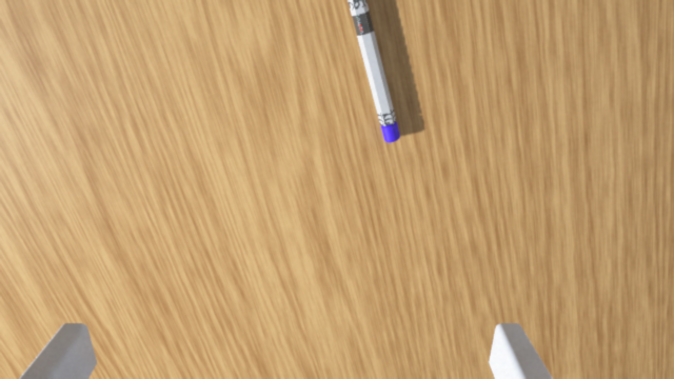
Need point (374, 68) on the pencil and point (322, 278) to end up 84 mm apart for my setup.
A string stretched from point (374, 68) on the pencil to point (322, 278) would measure 142 mm.
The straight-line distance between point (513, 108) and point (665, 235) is 134 mm.
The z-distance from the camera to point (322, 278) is 337 mm.
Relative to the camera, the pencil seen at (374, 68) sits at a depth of 273 mm.
